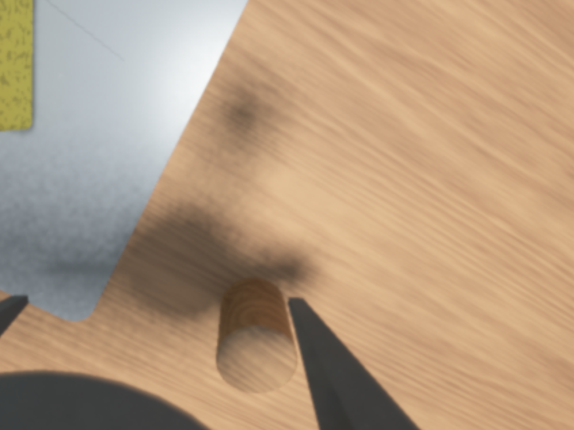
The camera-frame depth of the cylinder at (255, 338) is 5 inches.
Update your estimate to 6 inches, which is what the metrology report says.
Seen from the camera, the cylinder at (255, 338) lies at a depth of 6 inches.
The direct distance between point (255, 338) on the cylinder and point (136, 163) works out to 4 inches.
